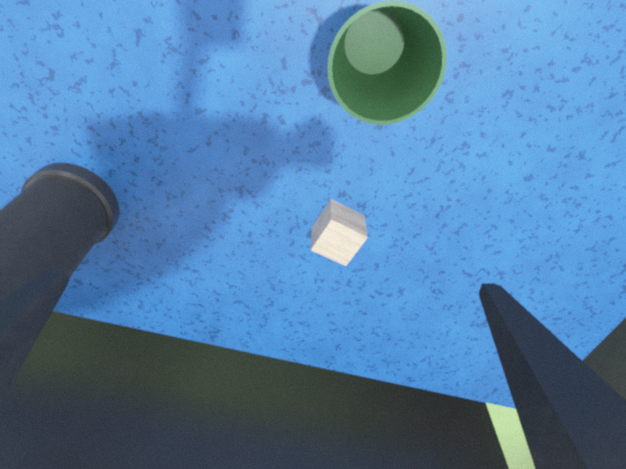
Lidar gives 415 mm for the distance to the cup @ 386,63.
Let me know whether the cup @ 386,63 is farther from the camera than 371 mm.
Yes
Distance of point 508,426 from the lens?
2459 mm
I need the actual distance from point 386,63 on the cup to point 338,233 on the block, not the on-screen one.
182 mm
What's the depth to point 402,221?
522 mm
